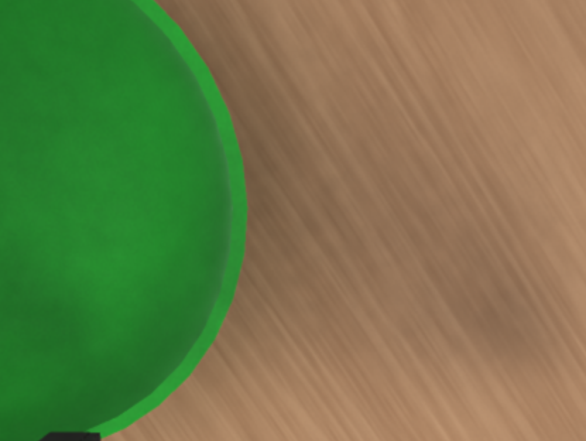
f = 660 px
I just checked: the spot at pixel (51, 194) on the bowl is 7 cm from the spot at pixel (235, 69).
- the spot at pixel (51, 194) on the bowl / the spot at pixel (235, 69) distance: 7 cm.
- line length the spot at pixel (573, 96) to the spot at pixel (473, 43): 3 cm.
